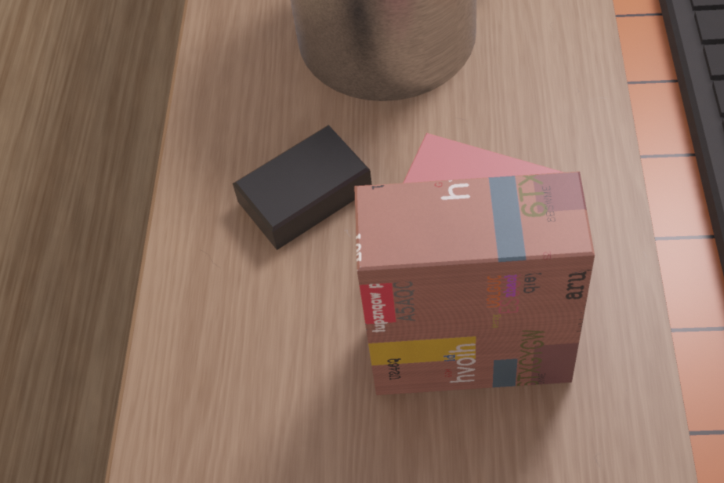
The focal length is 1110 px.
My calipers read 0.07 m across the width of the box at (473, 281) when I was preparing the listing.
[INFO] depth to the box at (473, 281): 0.33 m
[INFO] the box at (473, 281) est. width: 0.07 m
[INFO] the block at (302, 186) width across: 0.03 m
